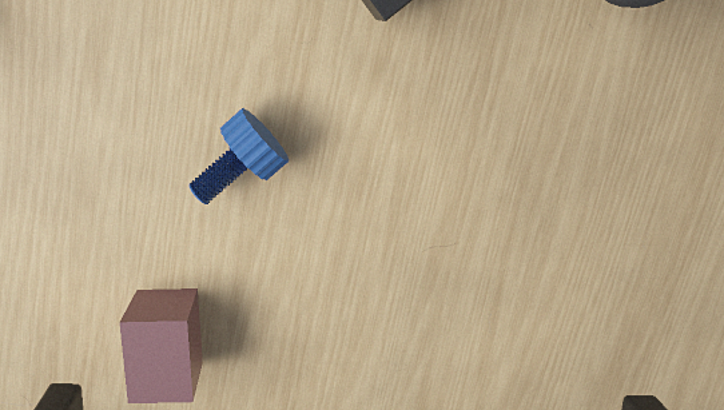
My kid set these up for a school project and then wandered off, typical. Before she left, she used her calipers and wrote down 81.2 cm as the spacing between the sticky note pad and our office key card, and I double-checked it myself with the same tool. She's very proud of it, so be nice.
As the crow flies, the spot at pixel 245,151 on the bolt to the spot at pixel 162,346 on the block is 9 cm.
